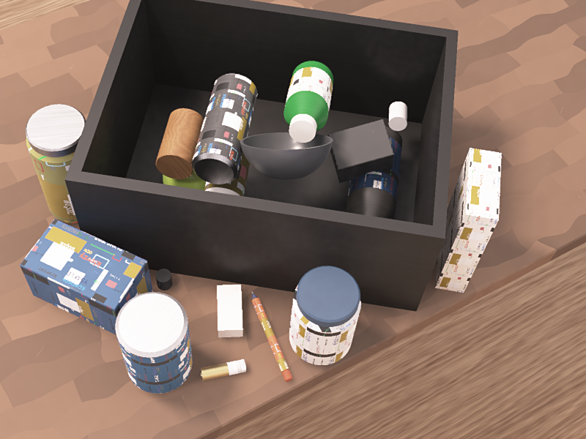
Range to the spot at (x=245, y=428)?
185 cm
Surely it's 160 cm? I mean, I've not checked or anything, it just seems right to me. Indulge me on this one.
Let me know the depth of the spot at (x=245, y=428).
185 cm
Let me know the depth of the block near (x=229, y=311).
98.5 cm
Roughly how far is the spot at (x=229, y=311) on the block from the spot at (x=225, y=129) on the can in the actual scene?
21 cm
